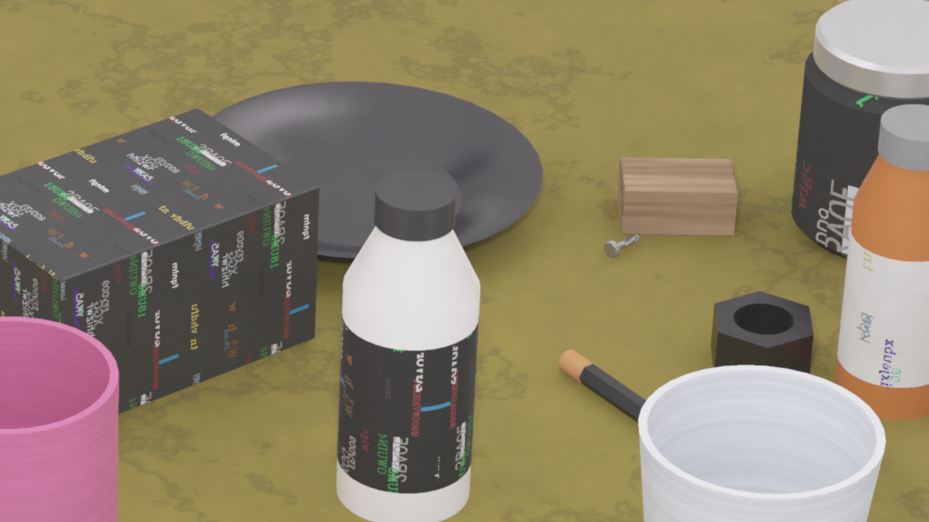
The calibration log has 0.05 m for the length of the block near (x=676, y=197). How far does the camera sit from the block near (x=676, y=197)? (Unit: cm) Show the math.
True size = 5.0 cm, as given
Edge pixels: (617, 195), (736, 197)
Apparent size = √((736 - 617)² + (197 - 195)²) = 119 px
Focal length ≈ 4350 px
Depth = focal length × true size / apparent size = 4350 × 5.0 / 119 = 182.8 cm
